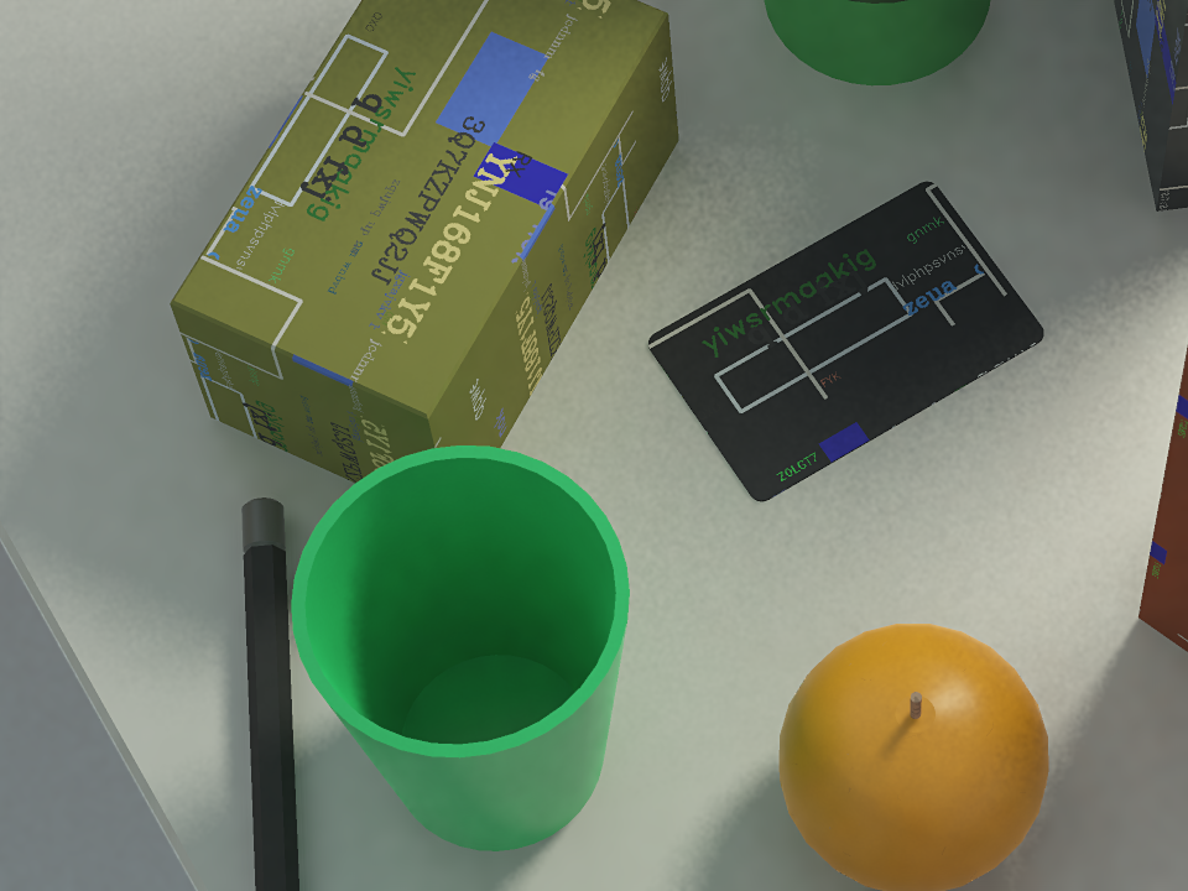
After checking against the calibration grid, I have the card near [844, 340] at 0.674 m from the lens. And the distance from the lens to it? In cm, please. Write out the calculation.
Distance from the camera ≈ 67.4 cm (given)
No estimate is needed, so the answer is 67.4 cm.
